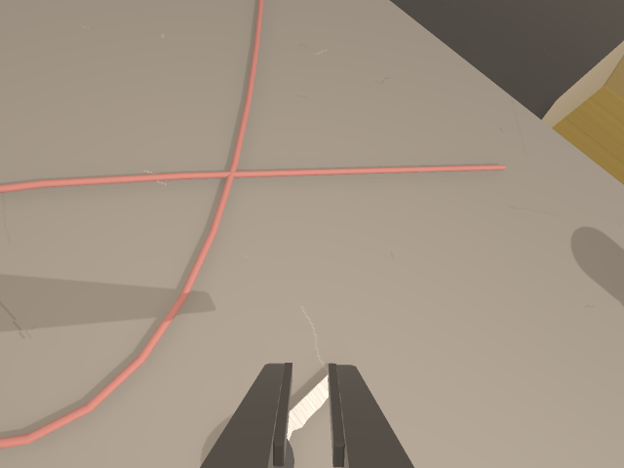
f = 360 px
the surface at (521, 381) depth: 15.9 cm
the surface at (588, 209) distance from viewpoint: 21.4 cm
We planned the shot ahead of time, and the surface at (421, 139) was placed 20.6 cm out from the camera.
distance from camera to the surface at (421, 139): 20.6 cm
